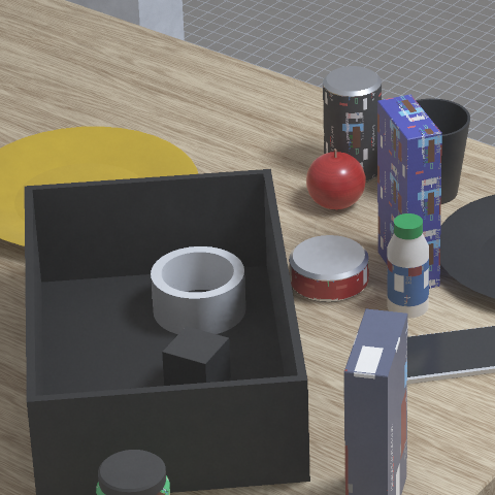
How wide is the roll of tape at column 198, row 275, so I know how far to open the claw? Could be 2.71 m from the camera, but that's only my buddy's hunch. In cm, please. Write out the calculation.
Distance from the camera ~ 251.2 cm
Opposite edges: (151, 292), (245, 288)
Size in pixels = sqrt((245 - 151)**2 + (292 - 288)**2) = 94 px
Focal length ~ 2420 px
Physical size = distance from the camera * size in pixels / focal length = 251.2 * 94 / 2420 = 9.8 cm
